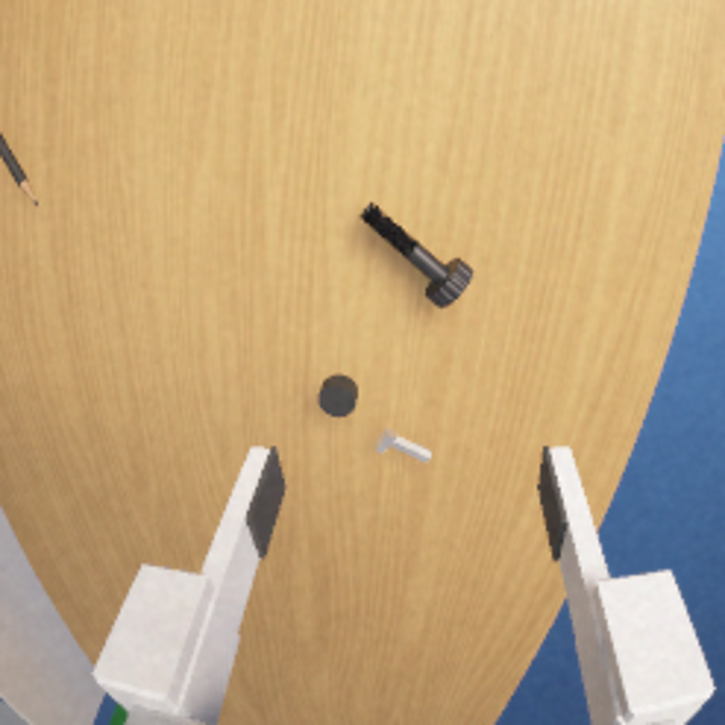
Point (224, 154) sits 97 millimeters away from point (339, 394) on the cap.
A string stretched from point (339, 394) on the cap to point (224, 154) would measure 97 millimeters.
